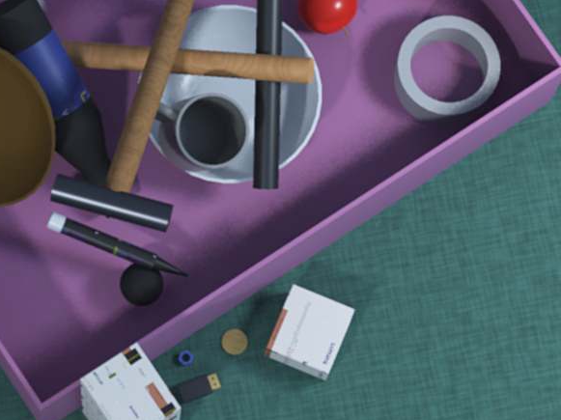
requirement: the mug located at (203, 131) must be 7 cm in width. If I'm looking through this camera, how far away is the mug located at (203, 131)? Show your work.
Physical span ≈ 9.0 cm
Edges: (158, 140), (249, 123)
Span in the image = sqrt((249 - 158)^2 + (140 - 123)^2) = 93 px
Focal length ≈ 3180 px
Depth = focal length * physical span / span in the image = 3180 * 9.0 / 93 = 307.7 cm
